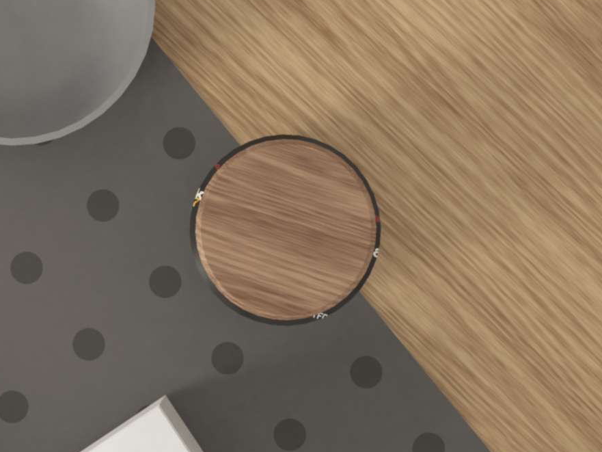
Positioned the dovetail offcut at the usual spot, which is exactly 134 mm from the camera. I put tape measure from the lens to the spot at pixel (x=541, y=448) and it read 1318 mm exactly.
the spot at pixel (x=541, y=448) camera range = 1318 mm
